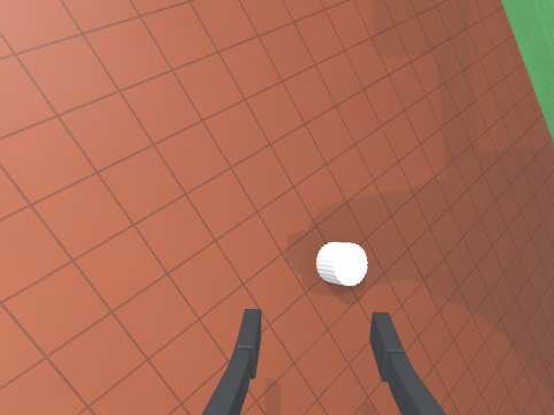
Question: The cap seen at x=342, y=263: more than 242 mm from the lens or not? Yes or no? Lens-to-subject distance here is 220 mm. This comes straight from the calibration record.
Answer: No

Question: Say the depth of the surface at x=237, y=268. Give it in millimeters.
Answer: 210

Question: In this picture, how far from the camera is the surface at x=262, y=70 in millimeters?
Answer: 226

